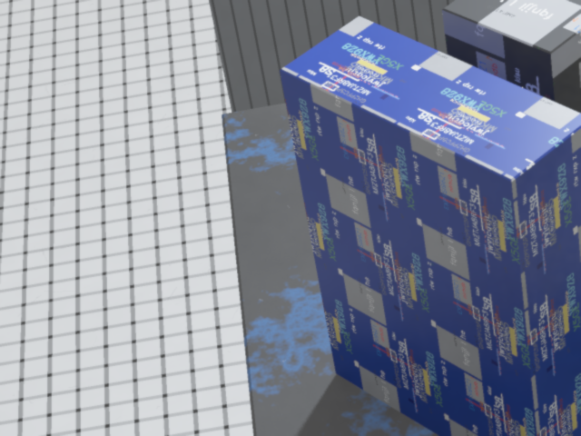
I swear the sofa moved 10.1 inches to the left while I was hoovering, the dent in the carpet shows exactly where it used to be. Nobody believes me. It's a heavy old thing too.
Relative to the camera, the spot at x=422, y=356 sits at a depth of 40.6 inches.
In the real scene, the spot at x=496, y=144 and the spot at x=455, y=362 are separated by 5.7 inches, point to point.
